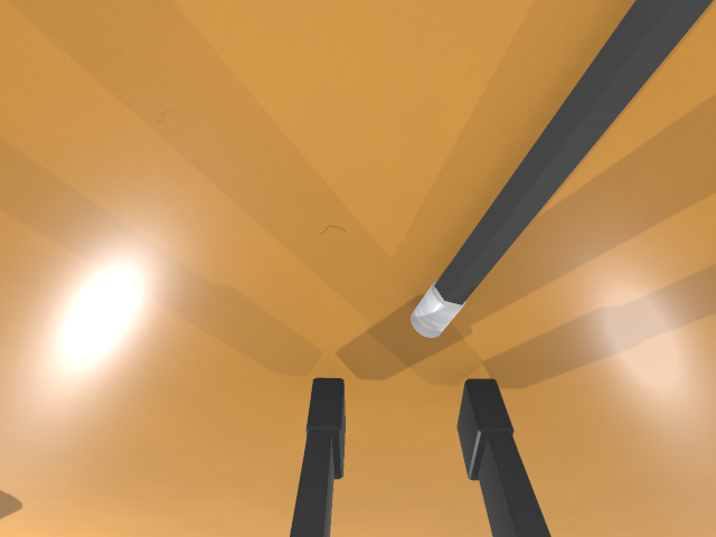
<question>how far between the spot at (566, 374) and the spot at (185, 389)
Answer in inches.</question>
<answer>Roughly 4 inches in a straight line.</answer>
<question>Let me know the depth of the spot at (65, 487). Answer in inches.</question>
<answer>8 inches or so.</answer>
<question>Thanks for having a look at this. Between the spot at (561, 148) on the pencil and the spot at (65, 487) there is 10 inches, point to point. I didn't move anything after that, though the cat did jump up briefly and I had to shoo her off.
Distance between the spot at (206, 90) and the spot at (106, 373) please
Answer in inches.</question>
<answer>Straight line: 4 inches.</answer>
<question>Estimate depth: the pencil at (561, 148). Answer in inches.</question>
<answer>It's 2 inches away.</answer>
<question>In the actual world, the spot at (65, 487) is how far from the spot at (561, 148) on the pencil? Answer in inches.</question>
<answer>10 inches</answer>
